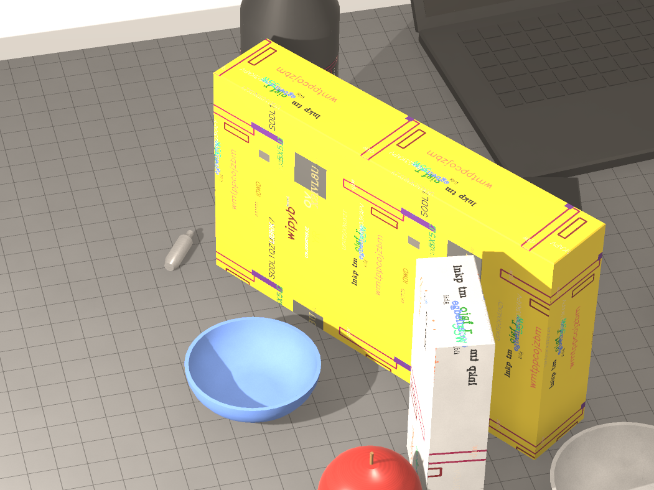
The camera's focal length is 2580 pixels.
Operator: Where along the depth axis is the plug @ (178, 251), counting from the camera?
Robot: 2.01 meters
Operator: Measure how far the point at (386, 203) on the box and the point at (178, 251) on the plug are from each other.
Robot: 0.24 meters
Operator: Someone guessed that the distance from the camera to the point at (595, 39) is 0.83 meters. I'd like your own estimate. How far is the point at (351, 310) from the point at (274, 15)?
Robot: 0.23 meters
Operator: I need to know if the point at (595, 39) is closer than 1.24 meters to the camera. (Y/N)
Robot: N
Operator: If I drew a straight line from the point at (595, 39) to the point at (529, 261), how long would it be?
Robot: 0.52 meters
